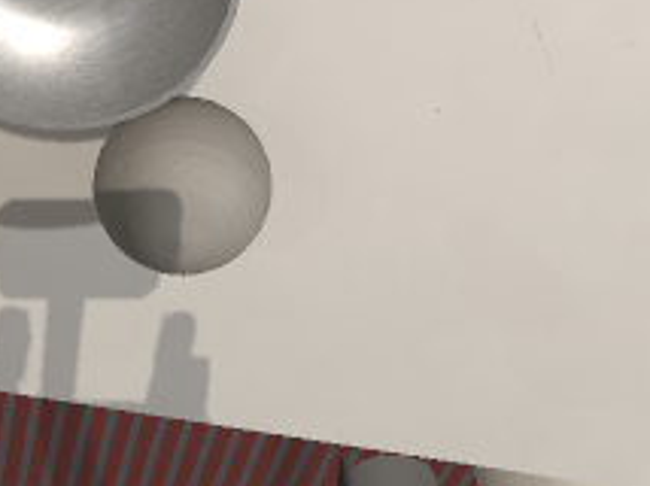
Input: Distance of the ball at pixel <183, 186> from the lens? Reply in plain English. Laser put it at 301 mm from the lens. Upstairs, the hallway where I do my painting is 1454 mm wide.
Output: Along the camera's viewing axis, the ball at pixel <183, 186> is 301 mm out.
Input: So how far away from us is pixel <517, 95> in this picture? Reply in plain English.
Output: The depth of pixel <517, 95> is 361 mm.
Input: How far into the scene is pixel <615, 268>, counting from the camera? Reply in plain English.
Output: Pixel <615, 268> sits 427 mm from the camera.
